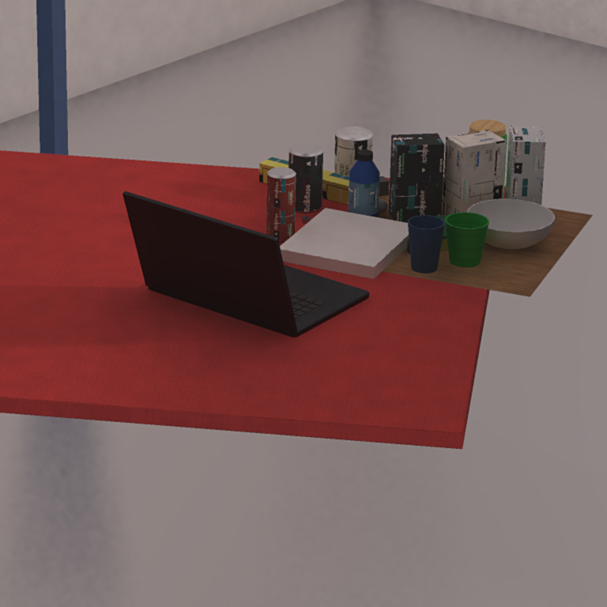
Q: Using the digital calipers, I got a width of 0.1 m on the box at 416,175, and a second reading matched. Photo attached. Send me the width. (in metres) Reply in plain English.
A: The width of the box at 416,175 is 0.1 m.
